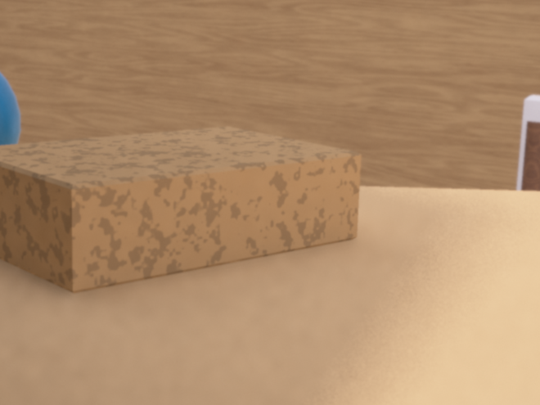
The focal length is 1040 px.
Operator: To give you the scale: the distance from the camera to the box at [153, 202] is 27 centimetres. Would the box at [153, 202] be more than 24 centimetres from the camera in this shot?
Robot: yes
